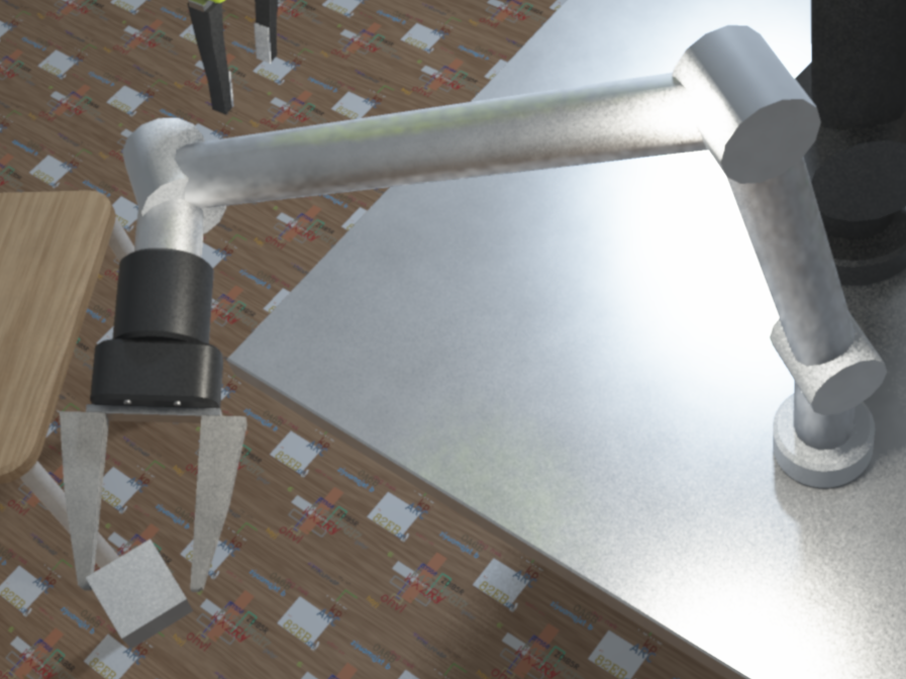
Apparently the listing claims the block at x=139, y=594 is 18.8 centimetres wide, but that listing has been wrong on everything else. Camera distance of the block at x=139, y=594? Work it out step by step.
Actual size ≈ 4.8 cm
Opposite edges: (107, 614), (172, 575)
Apparent size = sqrt((172 - 107)^2 + (614 - 575)^2) = 76 px
Focal length ≈ 1420 px
Distance = focal length * actual size / apparent size = 1420 * 4.8 / 76 = 89.7 cm
